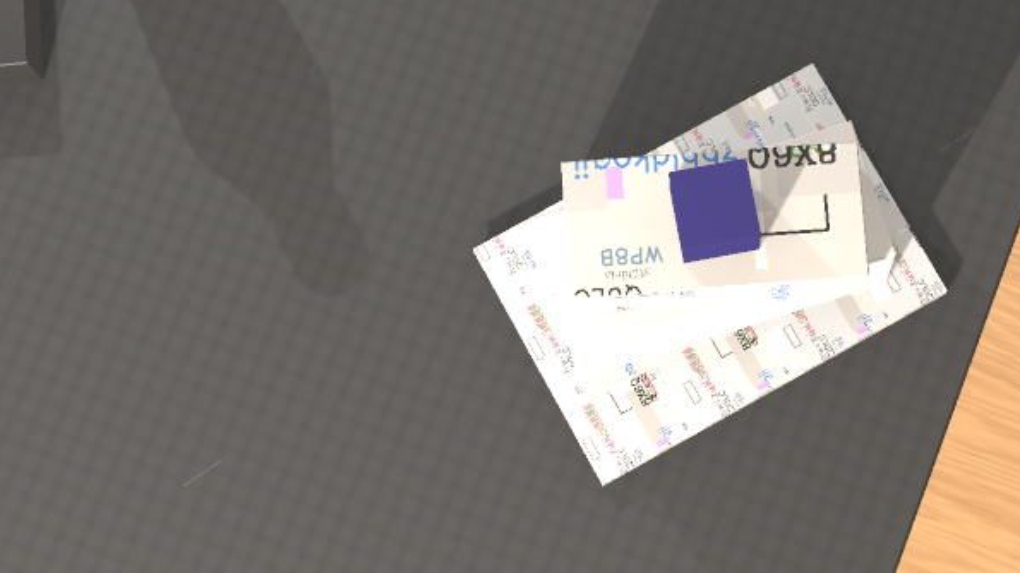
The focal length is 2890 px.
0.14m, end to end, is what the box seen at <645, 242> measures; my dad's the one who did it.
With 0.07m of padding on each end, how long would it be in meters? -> 0.28m.
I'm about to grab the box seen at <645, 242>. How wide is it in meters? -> 0.07m.
